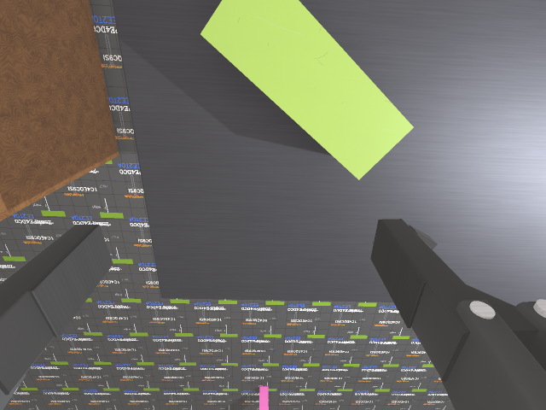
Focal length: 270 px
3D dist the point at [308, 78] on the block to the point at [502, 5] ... 181mm
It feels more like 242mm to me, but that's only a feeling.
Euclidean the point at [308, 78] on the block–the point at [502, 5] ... 181mm
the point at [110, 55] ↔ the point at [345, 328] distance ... 1385mm
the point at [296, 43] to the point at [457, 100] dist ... 171mm
